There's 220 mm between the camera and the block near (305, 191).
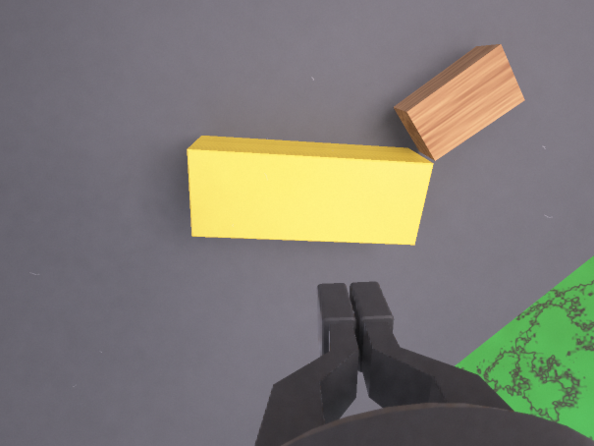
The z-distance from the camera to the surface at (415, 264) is 303 mm.
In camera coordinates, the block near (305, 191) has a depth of 220 mm.
